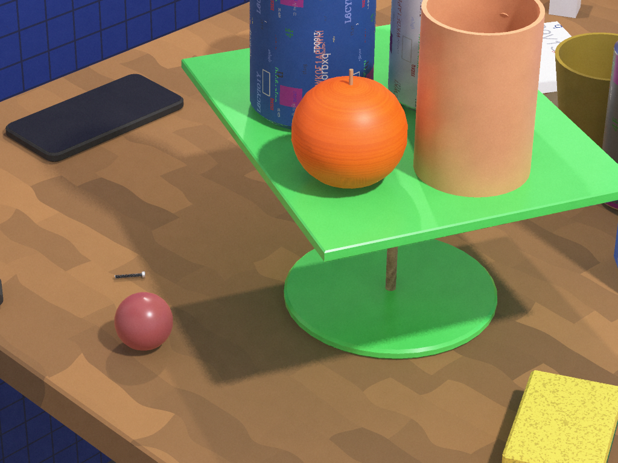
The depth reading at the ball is 120 cm.
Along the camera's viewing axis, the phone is 148 cm out.
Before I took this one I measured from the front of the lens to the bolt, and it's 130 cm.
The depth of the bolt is 130 cm.
